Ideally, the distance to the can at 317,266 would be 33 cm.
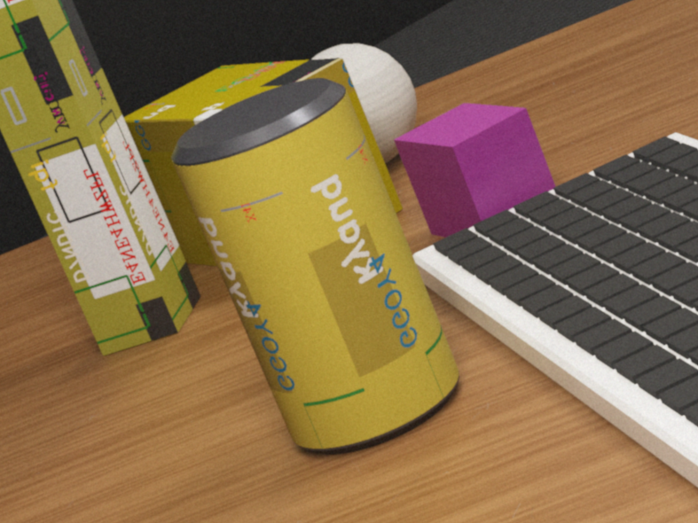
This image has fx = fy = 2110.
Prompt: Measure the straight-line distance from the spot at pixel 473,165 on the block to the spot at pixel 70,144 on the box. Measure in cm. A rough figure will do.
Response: 18

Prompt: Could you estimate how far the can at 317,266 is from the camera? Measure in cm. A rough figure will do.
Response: 72

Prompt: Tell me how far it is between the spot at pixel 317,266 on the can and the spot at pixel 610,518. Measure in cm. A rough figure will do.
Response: 15

